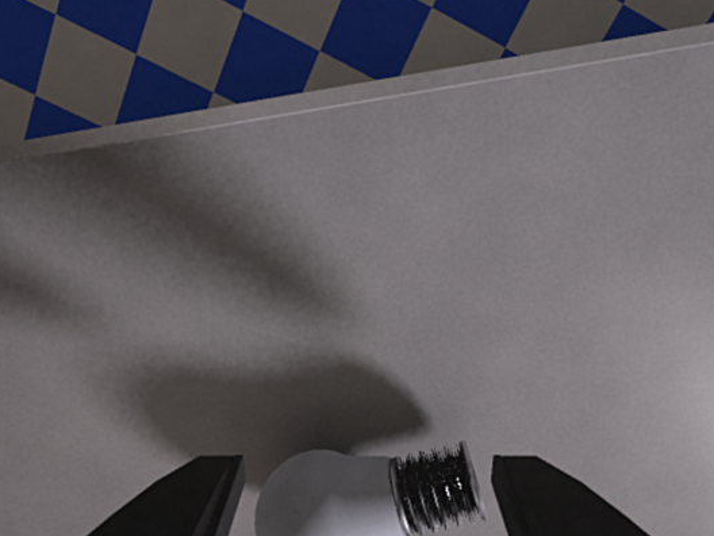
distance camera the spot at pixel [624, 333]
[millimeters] approximately 112 millimetres
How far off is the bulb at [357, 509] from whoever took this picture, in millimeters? approximately 100 millimetres
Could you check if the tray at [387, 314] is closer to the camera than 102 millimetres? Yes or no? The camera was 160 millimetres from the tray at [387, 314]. no
